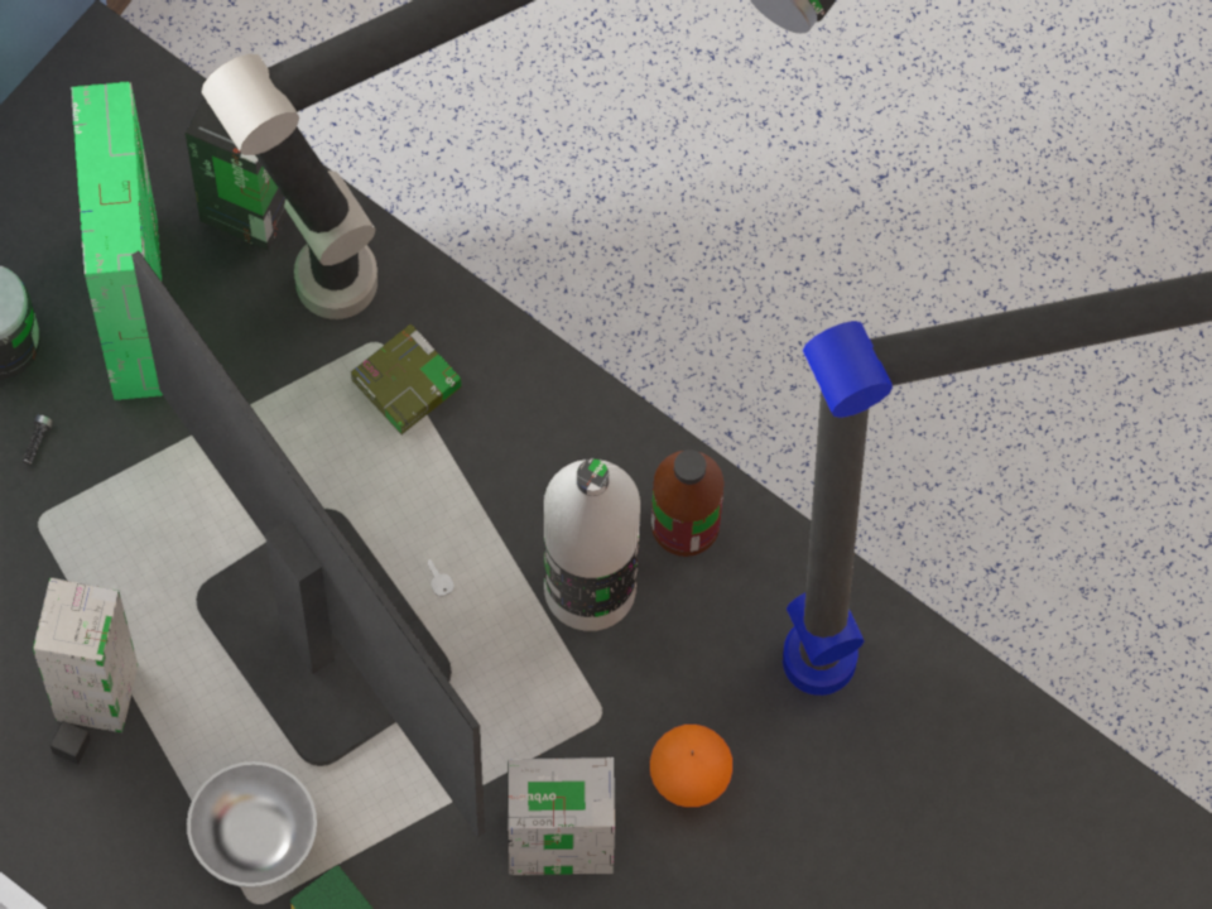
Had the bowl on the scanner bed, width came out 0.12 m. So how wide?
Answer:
It's 0.12 m.
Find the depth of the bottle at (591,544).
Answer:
4.45 m.
